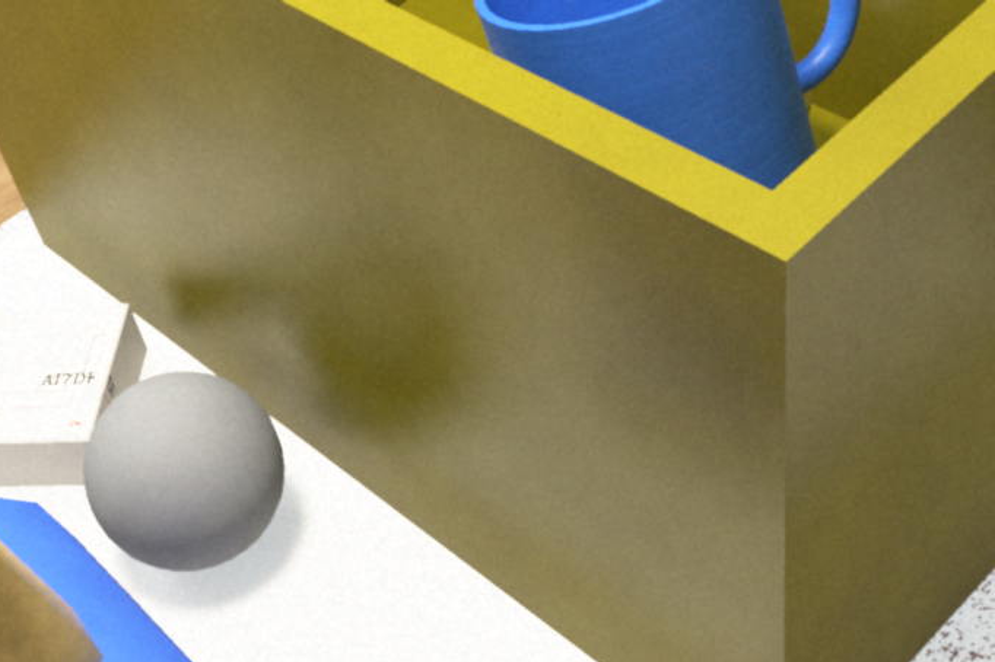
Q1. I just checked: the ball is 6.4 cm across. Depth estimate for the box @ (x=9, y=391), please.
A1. The camera is 58.7 cm from the box @ (x=9, y=391).

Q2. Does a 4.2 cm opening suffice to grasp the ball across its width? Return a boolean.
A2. False

